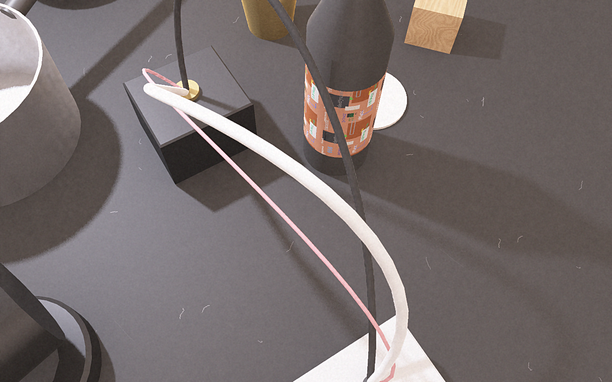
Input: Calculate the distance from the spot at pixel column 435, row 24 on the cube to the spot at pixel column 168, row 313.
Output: about 466 mm
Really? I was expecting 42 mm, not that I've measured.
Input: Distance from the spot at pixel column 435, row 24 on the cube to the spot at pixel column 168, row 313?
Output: about 466 mm
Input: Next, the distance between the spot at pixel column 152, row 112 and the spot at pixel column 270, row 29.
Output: about 217 mm
